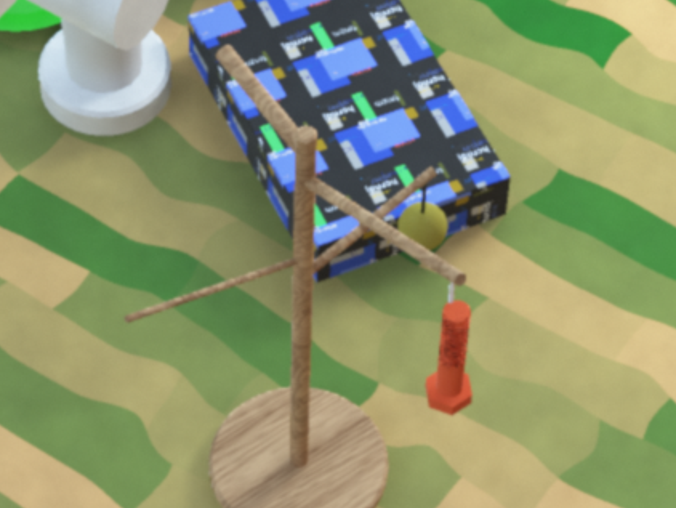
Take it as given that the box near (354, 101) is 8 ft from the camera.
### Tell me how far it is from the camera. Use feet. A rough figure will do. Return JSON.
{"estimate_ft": 8}

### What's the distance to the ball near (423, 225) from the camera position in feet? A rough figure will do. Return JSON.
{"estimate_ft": 7}

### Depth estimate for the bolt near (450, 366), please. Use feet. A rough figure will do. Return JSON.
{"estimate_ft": 6}

